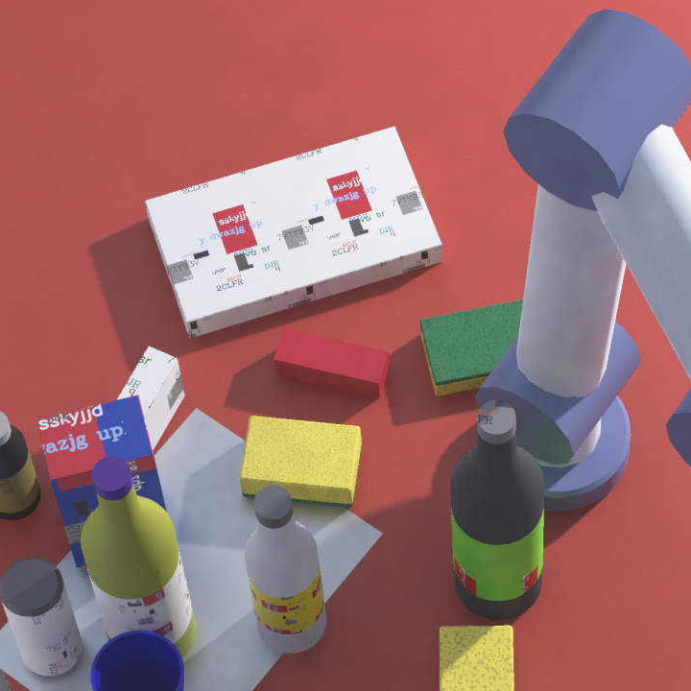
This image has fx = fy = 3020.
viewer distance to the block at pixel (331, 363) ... 268 centimetres
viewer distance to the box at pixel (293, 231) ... 274 centimetres
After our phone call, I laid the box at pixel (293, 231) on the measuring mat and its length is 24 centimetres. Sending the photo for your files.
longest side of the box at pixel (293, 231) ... 24 centimetres
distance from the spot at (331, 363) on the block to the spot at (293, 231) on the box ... 14 centimetres
